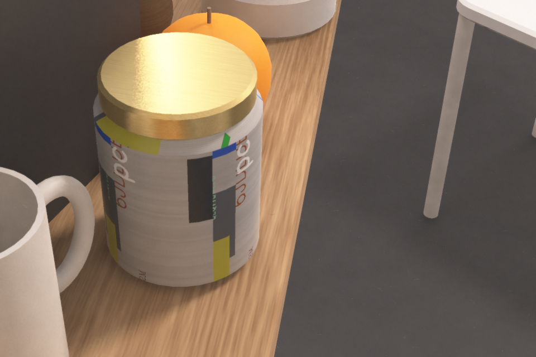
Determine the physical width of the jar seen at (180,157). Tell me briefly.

Around 8.1 cm across.

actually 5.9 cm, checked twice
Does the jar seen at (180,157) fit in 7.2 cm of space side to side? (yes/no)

yes

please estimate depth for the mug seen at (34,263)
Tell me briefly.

The depth is 28.1 cm.

